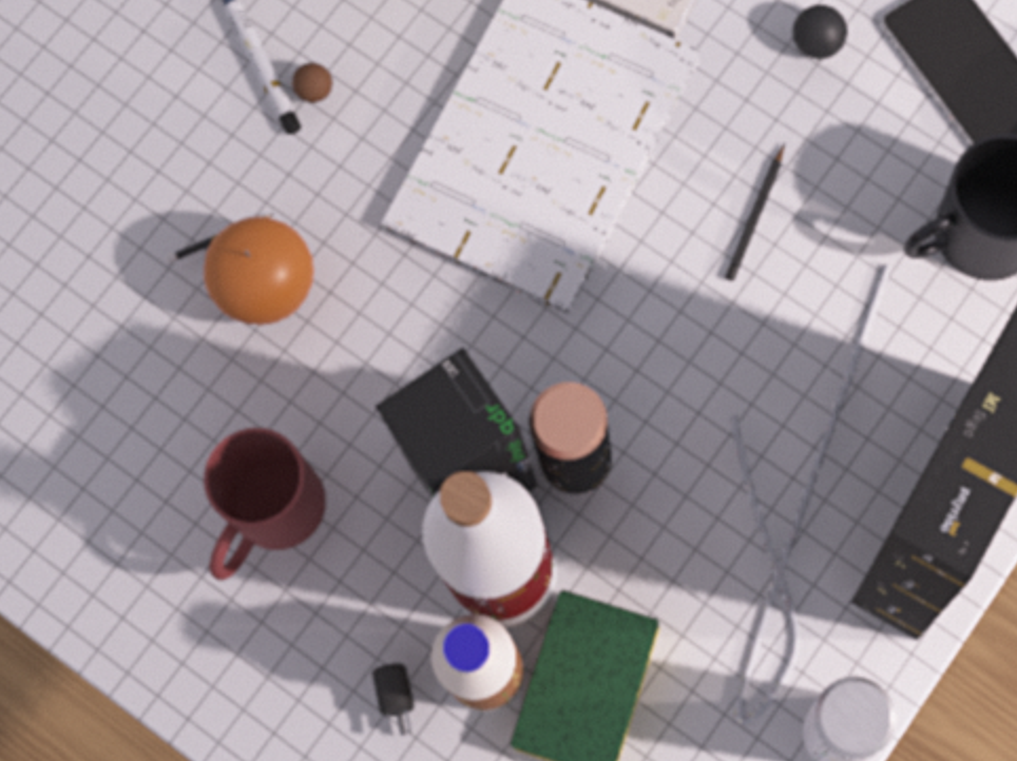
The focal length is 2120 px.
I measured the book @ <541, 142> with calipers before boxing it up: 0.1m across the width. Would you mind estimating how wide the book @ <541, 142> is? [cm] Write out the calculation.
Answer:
Actual size = 10.0 cm (from the question)
There's nothing to calculate: the width is 10.0 cm.
